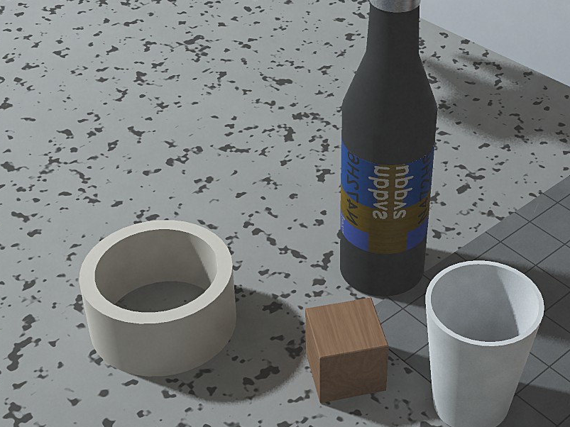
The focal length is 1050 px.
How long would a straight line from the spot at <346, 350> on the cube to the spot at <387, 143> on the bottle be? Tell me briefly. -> Just about 12.7 centimeters.
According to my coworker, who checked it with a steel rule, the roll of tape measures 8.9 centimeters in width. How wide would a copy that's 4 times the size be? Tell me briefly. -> That would be 35.6 centimeters.
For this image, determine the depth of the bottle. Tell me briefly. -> The depth is 63 centimeters.
